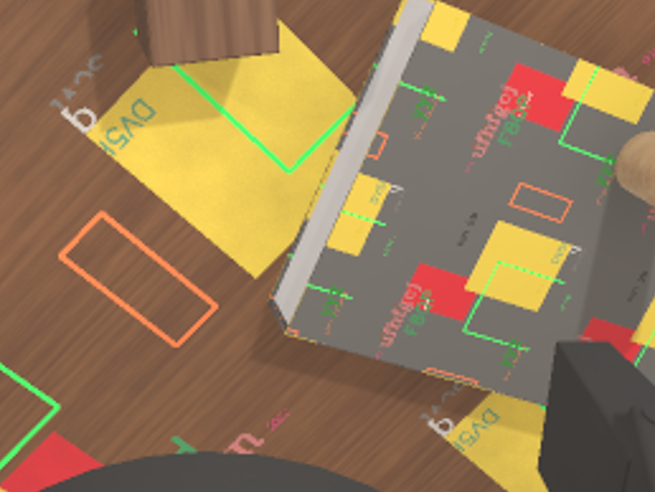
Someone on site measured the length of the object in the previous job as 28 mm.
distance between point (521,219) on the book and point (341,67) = 97 mm
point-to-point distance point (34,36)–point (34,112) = 30 mm
